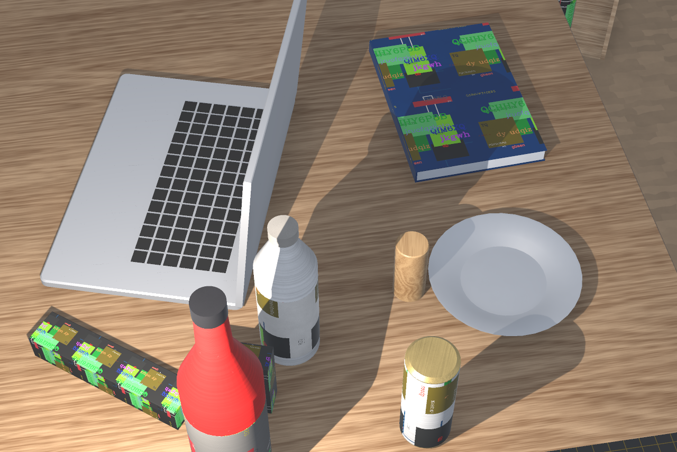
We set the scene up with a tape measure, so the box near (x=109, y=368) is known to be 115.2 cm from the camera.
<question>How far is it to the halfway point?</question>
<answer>That comes to 57.6 cm.</answer>
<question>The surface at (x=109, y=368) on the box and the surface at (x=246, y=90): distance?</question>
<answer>I get 45.2 cm.</answer>
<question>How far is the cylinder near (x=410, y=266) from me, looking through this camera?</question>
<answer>It's 119.4 cm away.</answer>
